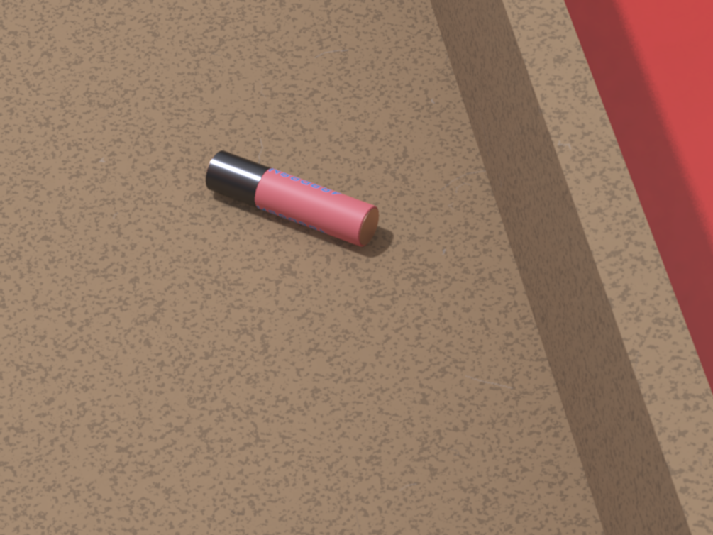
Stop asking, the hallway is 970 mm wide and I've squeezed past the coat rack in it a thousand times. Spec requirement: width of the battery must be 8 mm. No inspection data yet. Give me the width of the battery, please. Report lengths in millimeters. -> ~10 mm
